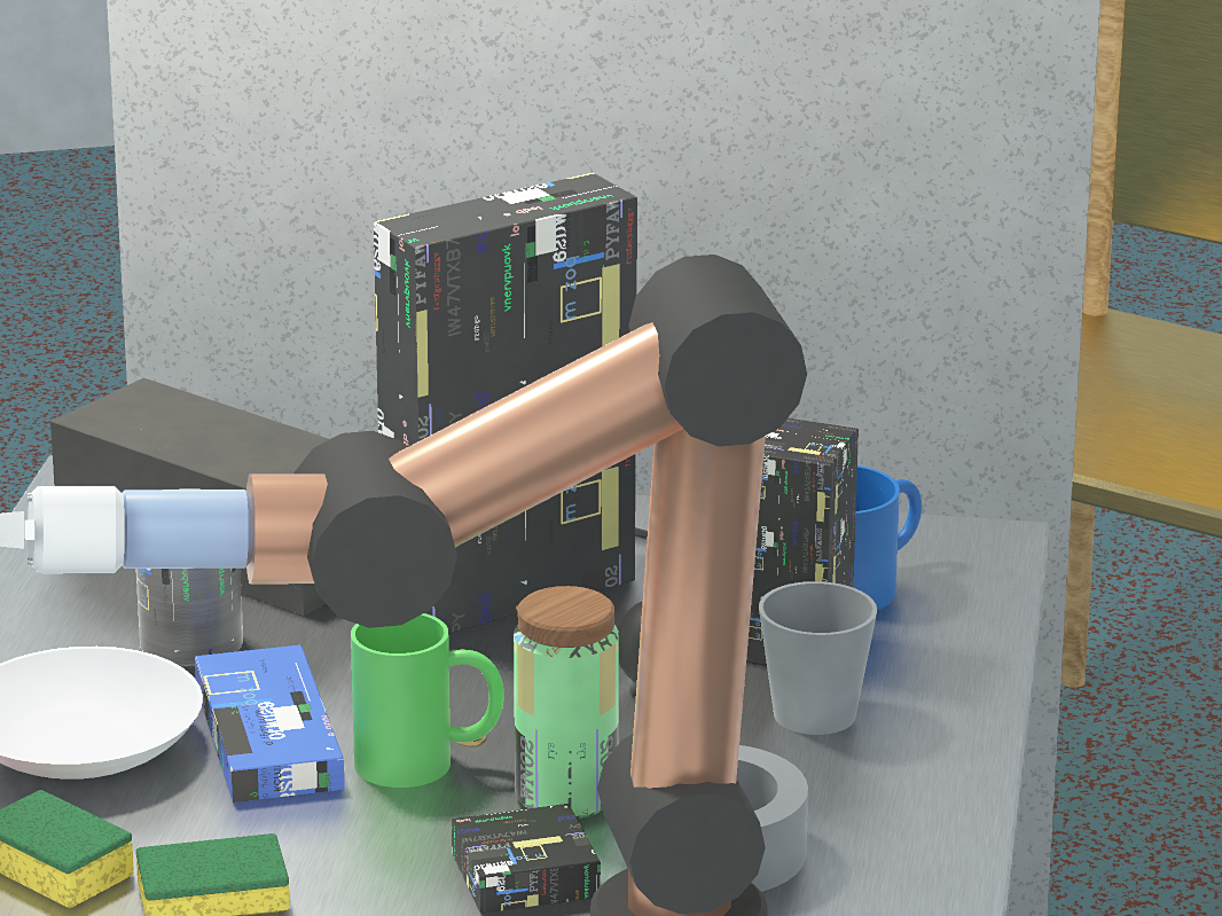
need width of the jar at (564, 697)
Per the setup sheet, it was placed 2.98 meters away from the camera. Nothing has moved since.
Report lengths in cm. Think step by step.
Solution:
Distance from the camera ≈ 298.0 cm (your figure)
Edges: (515, 702), (617, 702)
Size in pixels = 617 - 515 = 102 px
Focal length ≈ 3920 px
Physical size = distance from the camera × size in pixels / focal length = 298.0 × 102 / 3920 = 7.8 cm
